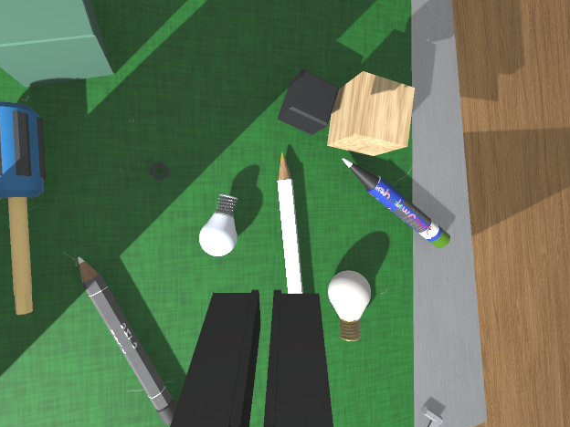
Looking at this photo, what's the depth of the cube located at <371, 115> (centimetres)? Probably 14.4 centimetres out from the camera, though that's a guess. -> The z-distance from the camera to the cube located at <371, 115> is 19.5 centimetres.
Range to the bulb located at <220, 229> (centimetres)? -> Measured from the camera, the bulb located at <220, 229> is 18.5 centimetres away.
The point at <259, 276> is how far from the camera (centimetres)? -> The point at <259, 276> is at a depth of 21.4 centimetres.
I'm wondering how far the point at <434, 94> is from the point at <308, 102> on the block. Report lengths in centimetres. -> The 3D distance between the point at <308, 102> on the block and the point at <434, 94> comes to 12.6 centimetres.
